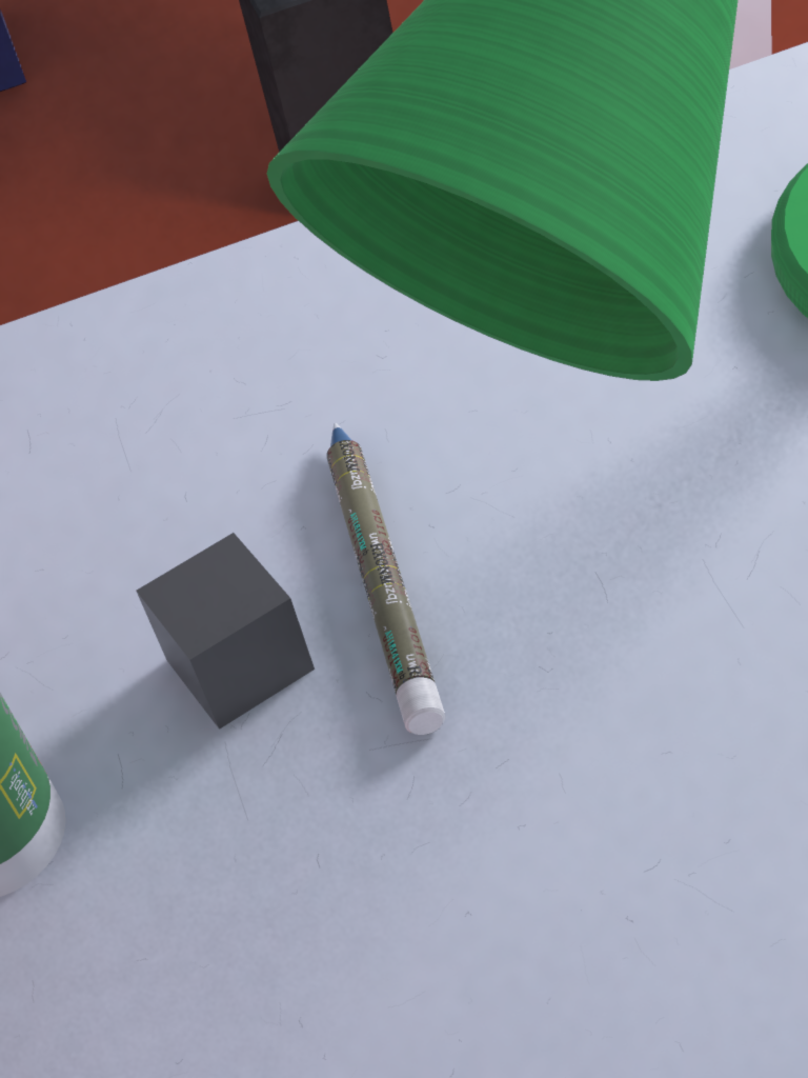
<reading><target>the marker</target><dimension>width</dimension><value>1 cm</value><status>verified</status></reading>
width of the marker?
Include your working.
Actual span ≈ 1.0 cm, as given
No estimate is needed, so the answer is 1.0 cm.
